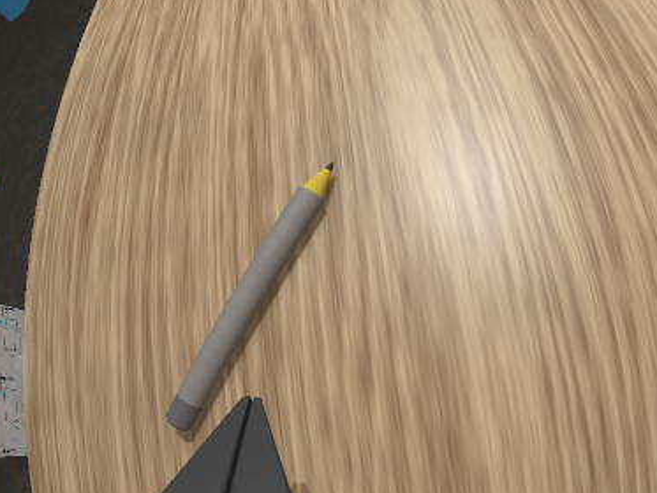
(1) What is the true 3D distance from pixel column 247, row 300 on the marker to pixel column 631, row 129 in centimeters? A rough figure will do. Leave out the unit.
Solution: 17
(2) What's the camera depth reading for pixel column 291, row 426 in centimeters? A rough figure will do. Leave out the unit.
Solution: 15
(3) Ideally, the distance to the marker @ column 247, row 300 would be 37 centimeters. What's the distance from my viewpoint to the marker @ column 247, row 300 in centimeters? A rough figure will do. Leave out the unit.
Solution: 16
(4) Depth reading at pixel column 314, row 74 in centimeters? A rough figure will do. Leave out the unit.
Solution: 20
